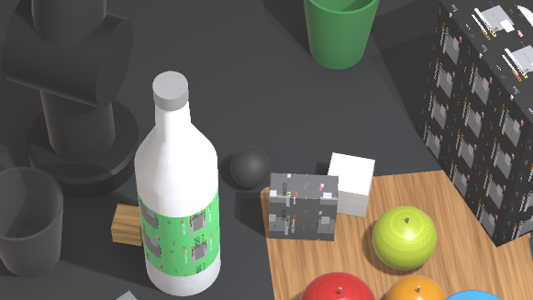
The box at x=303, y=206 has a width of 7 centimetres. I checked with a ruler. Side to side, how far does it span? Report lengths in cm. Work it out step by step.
True size ≈ 7.0 cm (from the question)
So the width is 7.0 cm.
